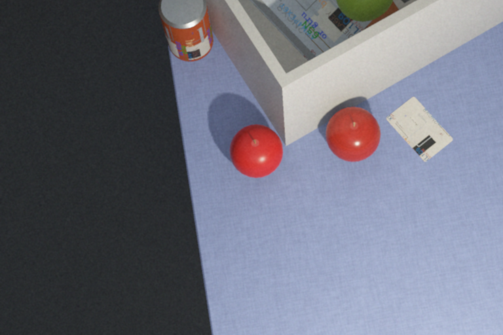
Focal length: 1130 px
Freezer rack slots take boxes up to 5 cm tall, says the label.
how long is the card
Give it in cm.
roughly 8 cm
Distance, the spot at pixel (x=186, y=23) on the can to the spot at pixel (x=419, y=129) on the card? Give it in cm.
roughly 36 cm
